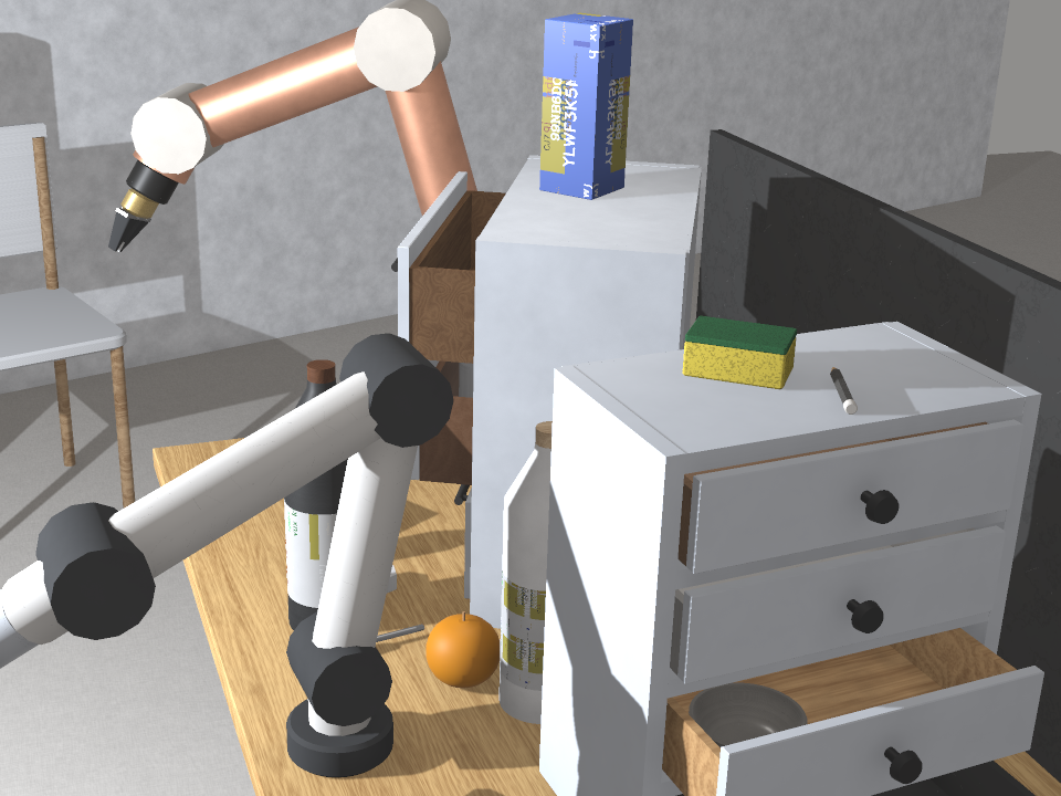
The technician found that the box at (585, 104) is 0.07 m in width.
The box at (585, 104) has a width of 0.07 m.
